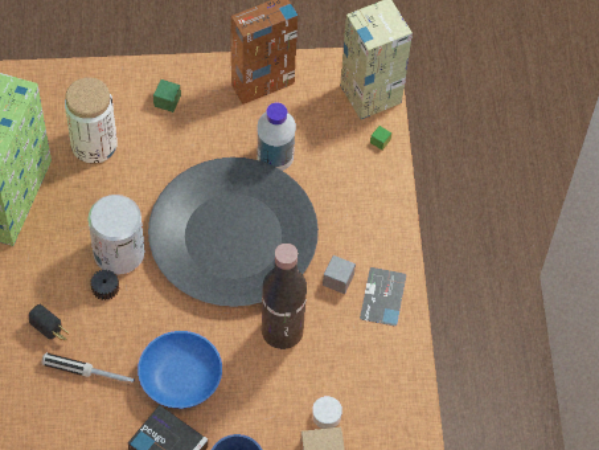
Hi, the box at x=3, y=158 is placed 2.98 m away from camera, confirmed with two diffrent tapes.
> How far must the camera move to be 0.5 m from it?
2.48 m
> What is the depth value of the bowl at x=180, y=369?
3.08 m
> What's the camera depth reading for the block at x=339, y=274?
3.14 m
